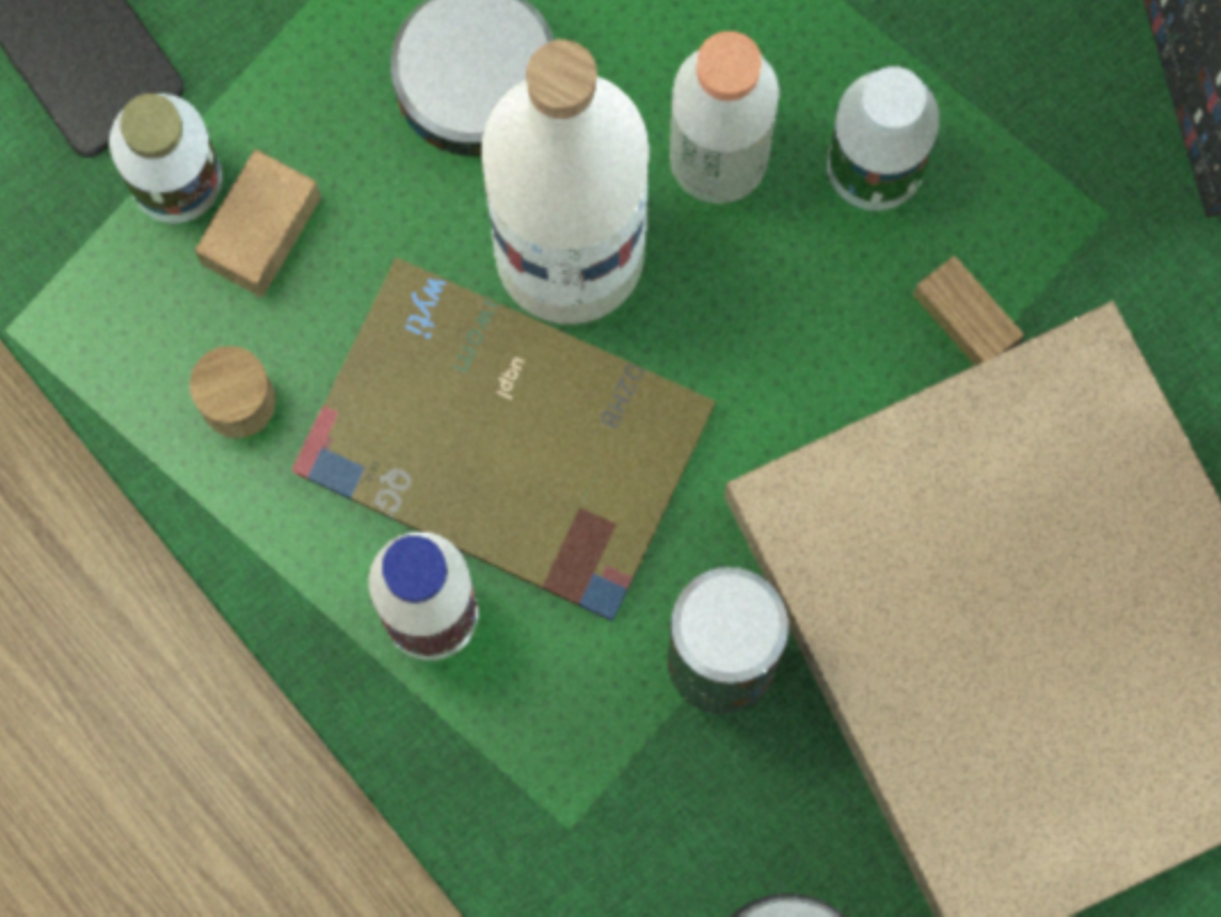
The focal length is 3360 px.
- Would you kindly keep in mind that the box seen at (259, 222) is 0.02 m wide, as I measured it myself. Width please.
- The width of the box seen at (259, 222) is 0.02 m.
